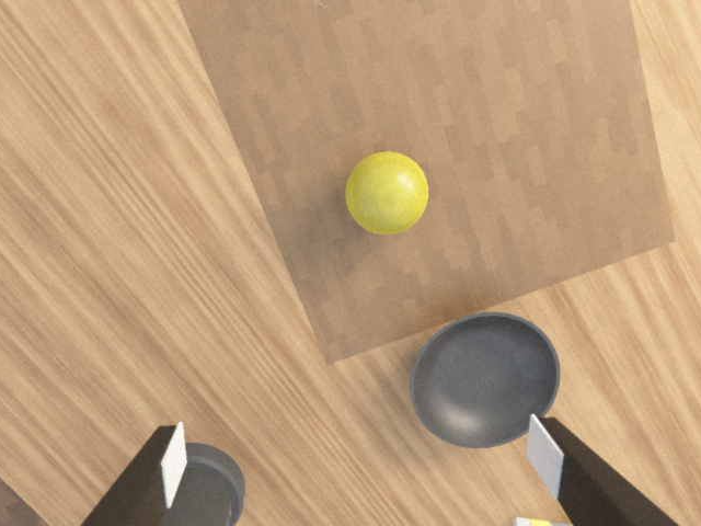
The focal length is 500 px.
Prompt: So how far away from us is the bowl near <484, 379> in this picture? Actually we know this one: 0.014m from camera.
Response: Roughly 0.422m. The 0.014m figure must have the wrong number or unit.

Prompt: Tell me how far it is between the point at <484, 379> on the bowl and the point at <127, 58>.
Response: Roughly 0.366m.

